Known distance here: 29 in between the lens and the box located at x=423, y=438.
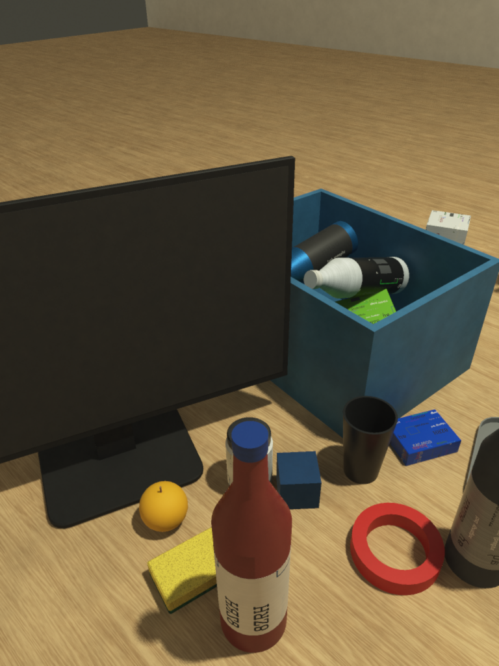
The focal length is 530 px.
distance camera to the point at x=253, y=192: 23.5 in.
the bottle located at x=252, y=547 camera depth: 17.1 in.
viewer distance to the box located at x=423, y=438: 29 in.
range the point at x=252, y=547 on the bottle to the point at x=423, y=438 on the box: 15.3 in.
